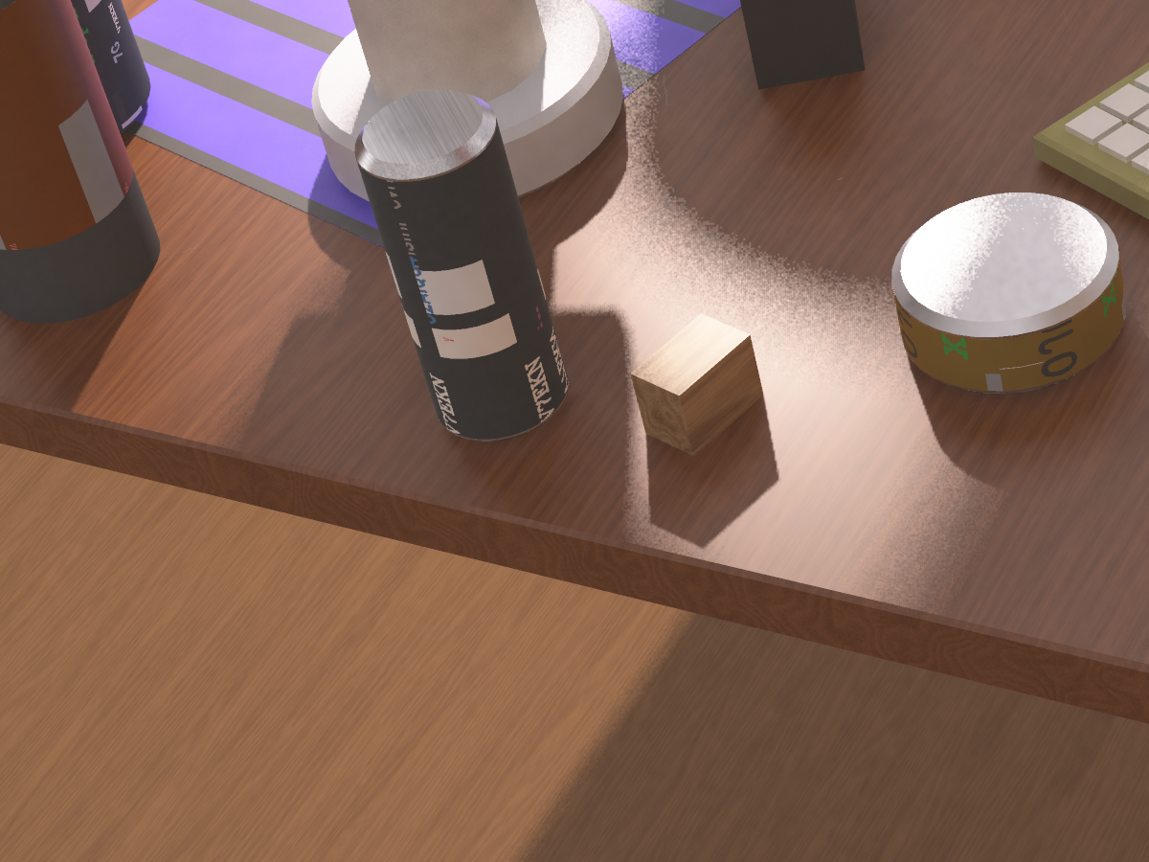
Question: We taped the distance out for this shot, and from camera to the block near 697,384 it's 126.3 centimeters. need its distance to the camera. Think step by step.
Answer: Depth ≈ 126.3 cm (as stated)
So the depth is 126.3 cm.
